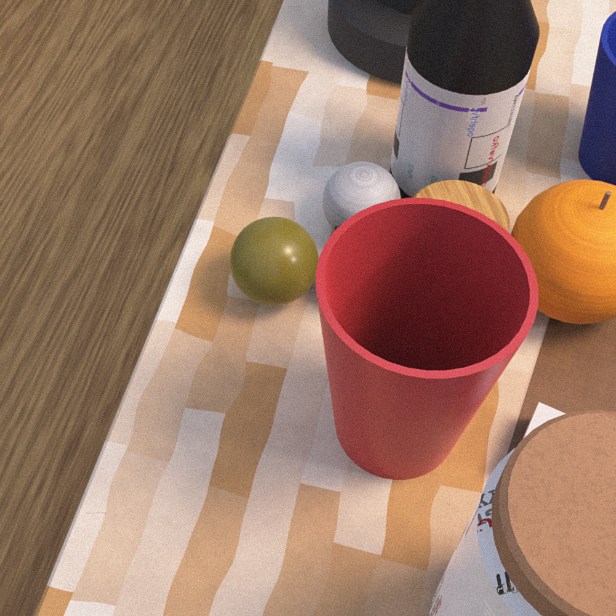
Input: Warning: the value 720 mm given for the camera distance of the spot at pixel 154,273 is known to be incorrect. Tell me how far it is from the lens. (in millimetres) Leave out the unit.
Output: 1330
